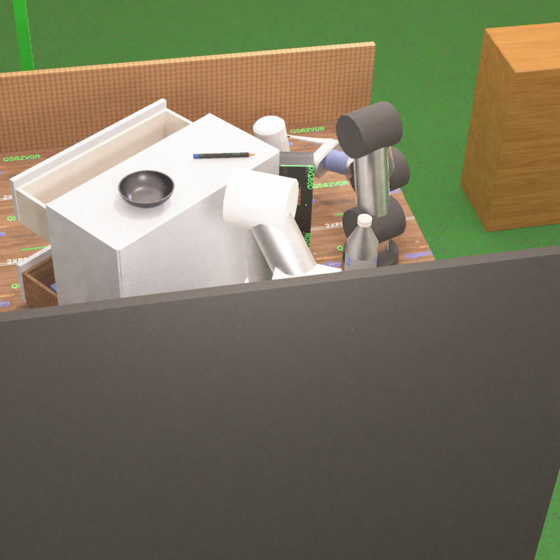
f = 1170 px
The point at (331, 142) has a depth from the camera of 2.8 meters.
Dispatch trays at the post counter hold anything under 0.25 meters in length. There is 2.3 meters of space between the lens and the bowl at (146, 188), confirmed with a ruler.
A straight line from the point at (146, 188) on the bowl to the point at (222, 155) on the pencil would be 0.2 meters long.
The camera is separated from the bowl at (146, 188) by 2.3 meters.
